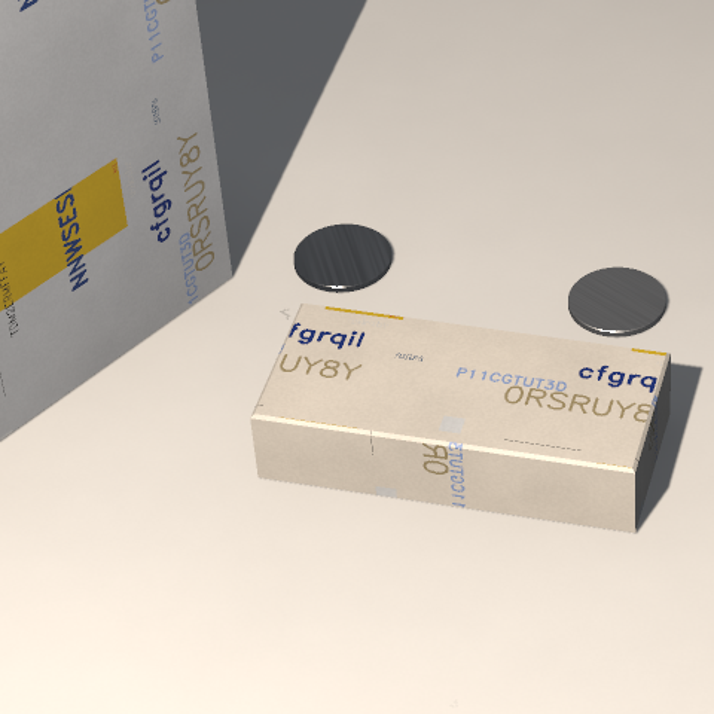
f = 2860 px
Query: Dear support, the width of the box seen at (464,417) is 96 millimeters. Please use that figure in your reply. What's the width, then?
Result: 96 millimeters
